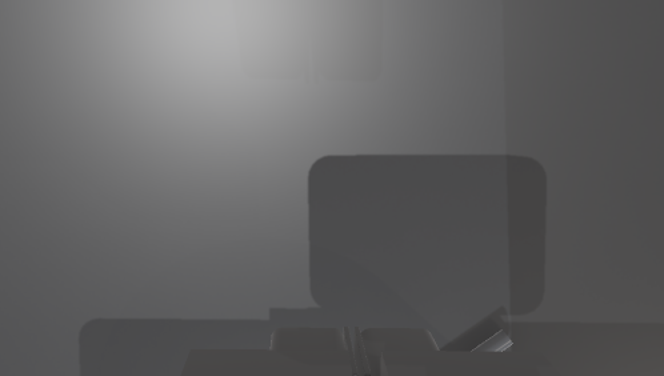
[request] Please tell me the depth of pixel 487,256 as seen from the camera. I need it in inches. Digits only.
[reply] 6.7
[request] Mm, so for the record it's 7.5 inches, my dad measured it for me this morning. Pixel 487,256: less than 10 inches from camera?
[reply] Yes.
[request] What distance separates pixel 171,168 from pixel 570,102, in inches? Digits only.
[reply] 4
